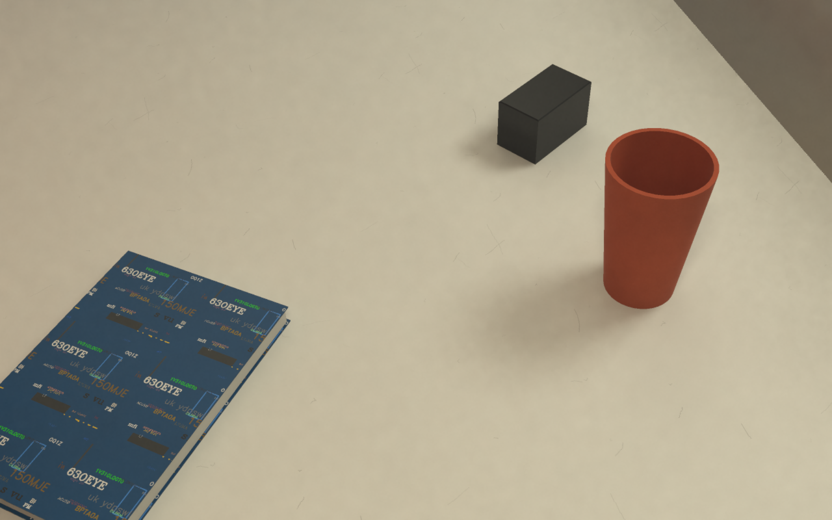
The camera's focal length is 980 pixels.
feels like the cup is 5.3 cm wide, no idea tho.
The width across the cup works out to 5.7 cm.
